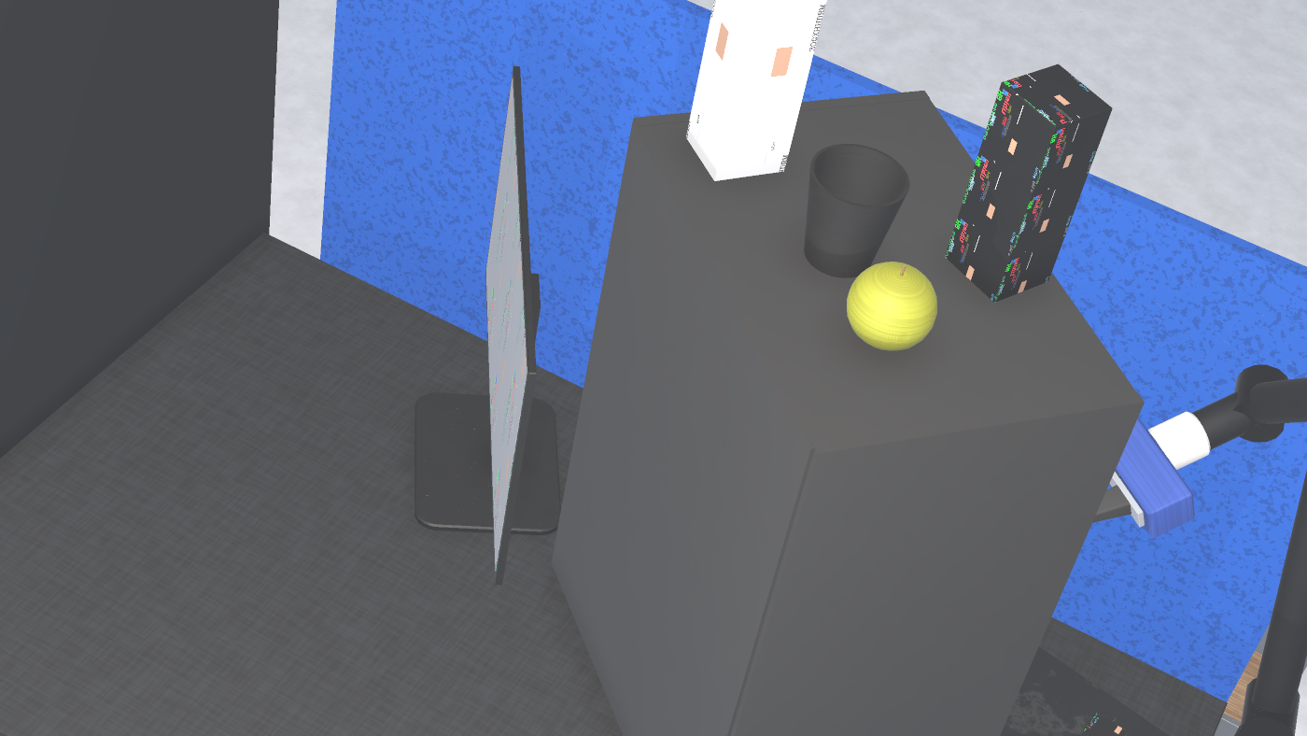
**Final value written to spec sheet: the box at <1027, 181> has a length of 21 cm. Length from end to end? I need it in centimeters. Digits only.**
21

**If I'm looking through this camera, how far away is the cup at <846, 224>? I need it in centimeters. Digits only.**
184

